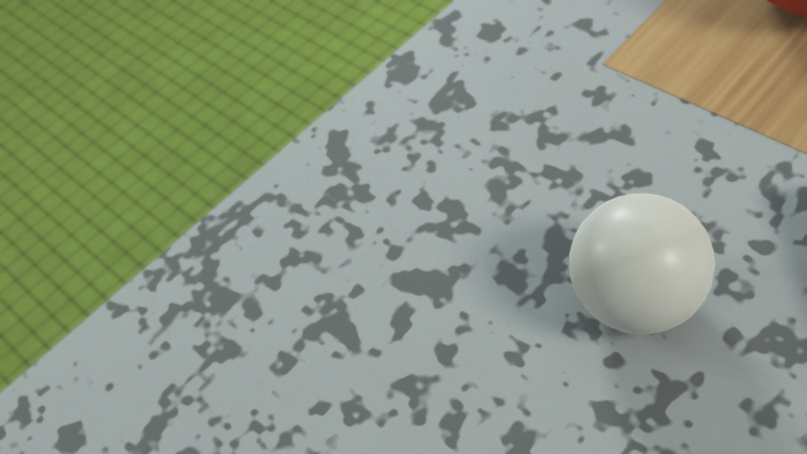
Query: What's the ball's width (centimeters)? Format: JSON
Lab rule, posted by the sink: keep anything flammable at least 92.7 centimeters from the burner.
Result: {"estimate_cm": 3.9}
